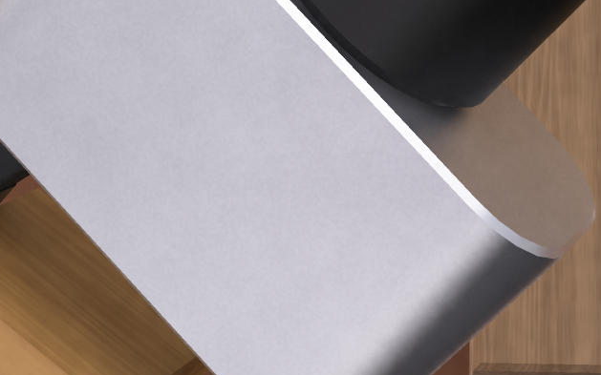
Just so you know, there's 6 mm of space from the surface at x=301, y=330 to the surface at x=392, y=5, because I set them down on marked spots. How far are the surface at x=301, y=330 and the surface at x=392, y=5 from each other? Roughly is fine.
That 6 mm doesn't fit this picture. I'd estimate 6 centimeters.

